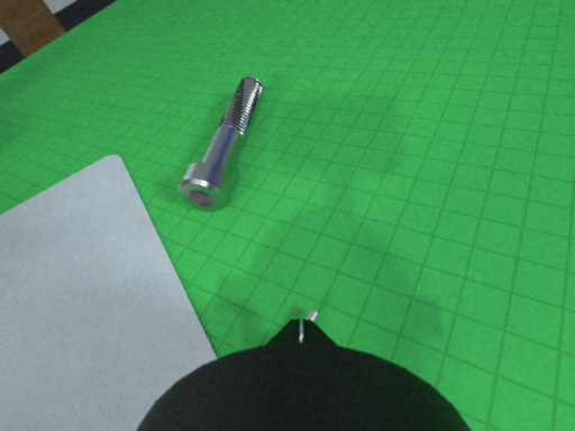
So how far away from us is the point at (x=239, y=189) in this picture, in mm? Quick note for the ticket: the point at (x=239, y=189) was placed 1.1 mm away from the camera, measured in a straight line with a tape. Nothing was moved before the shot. About 223 mm, going by the photo. Is 1.1 mm a typo?
